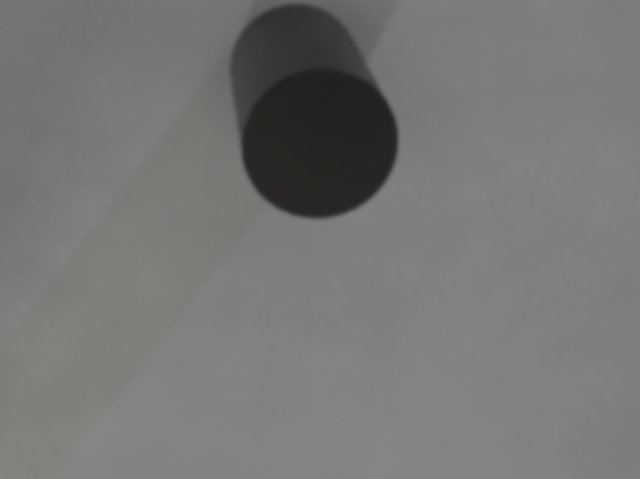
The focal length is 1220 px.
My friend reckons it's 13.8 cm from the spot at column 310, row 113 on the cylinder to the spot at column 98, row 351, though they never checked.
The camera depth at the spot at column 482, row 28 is 24.4 cm.
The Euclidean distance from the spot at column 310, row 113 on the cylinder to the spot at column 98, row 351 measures 9.3 cm.
